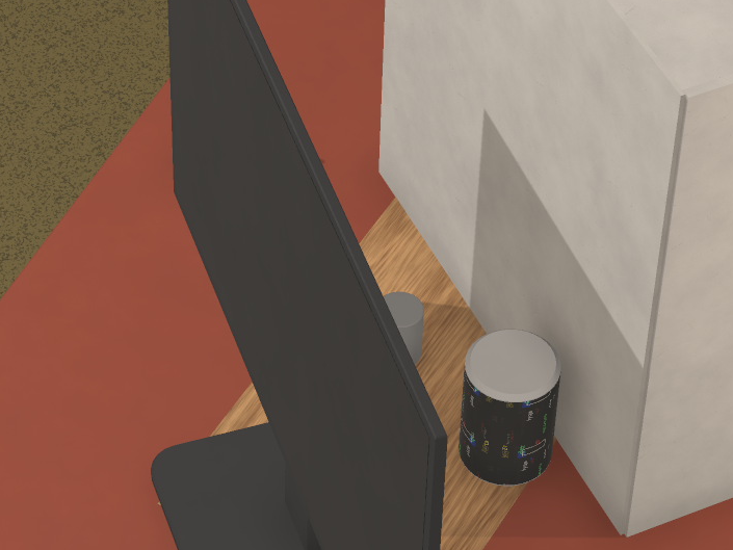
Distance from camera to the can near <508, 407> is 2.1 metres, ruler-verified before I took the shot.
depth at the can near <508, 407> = 2.1 metres.
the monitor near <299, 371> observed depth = 2 metres.
